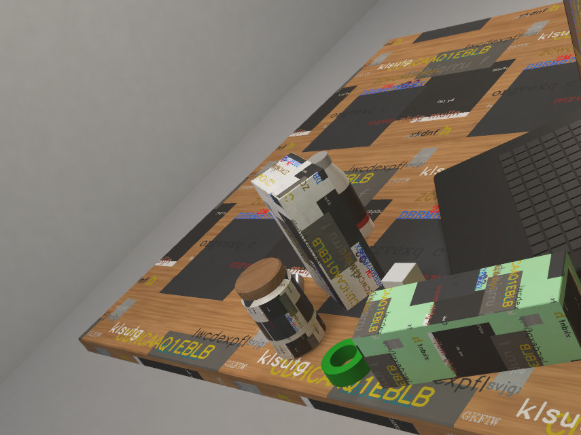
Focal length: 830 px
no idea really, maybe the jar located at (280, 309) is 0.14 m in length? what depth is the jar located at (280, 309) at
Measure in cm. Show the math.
Real span ≈ 11.7 cm
Edge pixels: (251, 265), (309, 352)
Span in the image = √((309 - 251)² + (352 - 265)²) = 105 px
Depth = focal length × real span / span in the image = 830 × 11.7 / 105 = 92.5 cm
